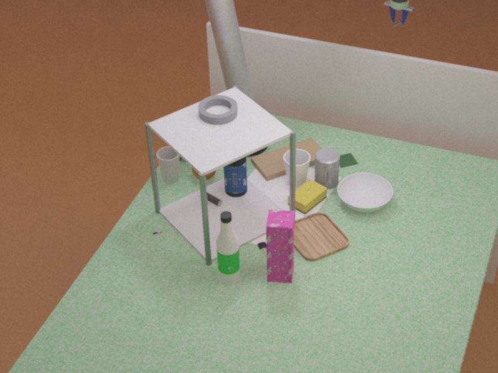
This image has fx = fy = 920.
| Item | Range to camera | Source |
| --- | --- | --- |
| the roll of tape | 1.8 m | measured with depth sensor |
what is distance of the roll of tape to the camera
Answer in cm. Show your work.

Depth = 180.0 cm (given)
There's nothing to calculate: the depth is 180.0 cm.
